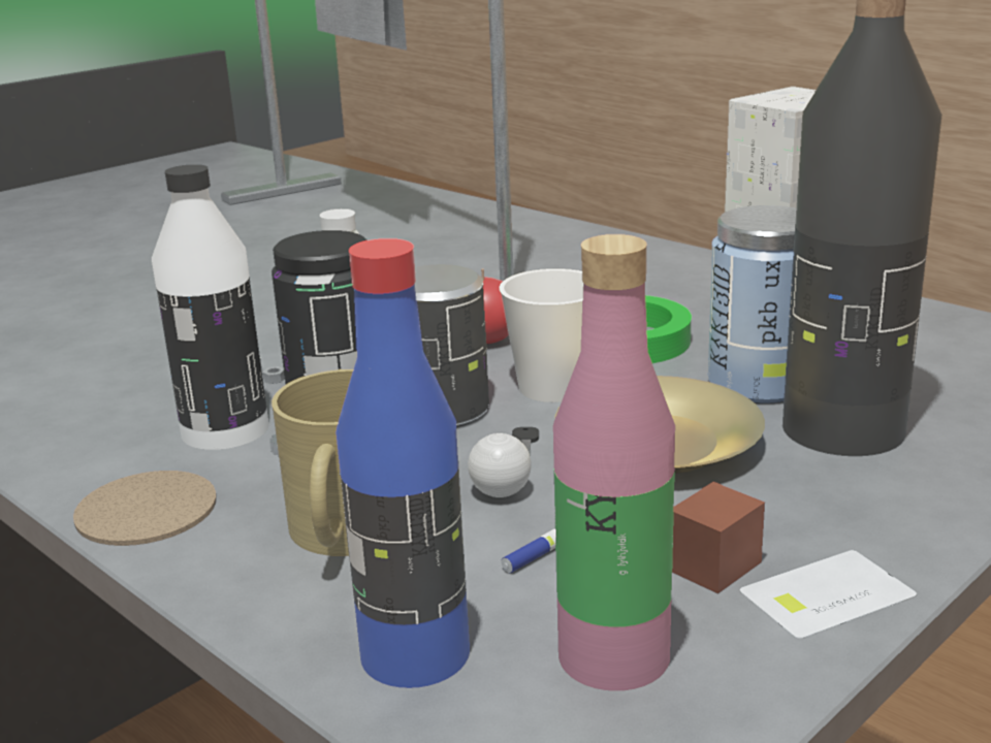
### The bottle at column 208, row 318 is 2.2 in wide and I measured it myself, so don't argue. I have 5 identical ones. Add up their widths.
It works out to 11 in.

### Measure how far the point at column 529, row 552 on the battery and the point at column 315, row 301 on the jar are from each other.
Straight line: 10.1 in.

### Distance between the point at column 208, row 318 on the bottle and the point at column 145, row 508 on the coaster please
It comes to 4.8 in.

